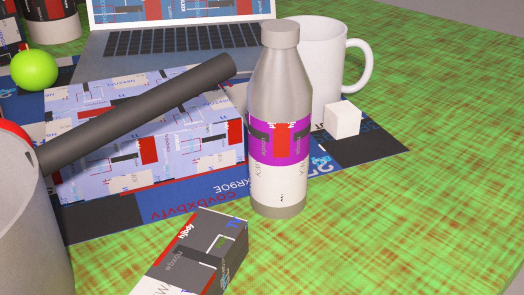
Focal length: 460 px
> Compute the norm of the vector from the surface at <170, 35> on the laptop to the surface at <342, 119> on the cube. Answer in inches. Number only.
15.5
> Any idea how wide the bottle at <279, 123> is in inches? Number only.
2.1
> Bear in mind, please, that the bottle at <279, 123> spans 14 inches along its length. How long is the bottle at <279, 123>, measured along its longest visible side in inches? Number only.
14
